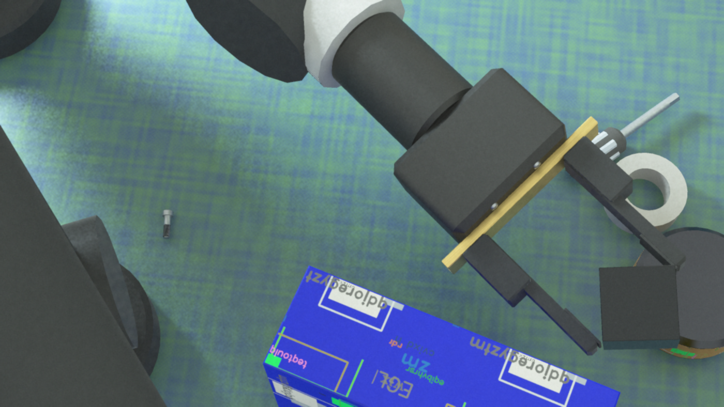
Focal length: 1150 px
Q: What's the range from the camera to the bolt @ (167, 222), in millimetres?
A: About 812 millimeters.
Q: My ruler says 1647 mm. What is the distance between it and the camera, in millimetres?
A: 1647 millimeters.
